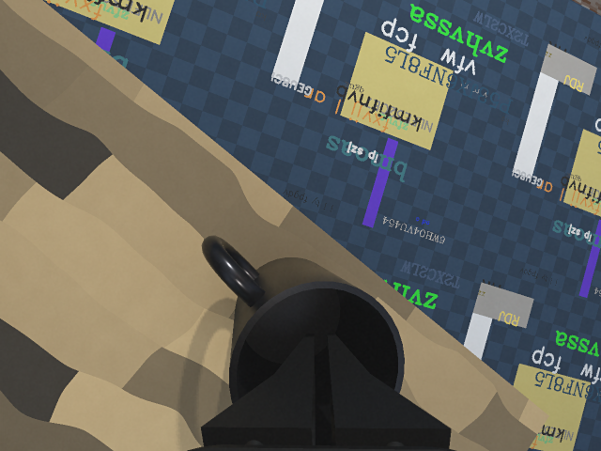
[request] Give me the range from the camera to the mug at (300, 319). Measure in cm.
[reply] 21.6
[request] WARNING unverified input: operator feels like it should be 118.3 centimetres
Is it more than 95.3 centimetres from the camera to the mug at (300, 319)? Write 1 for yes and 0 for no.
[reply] 0
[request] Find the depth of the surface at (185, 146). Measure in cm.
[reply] 20.5
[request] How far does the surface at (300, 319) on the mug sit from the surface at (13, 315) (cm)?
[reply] 17.5
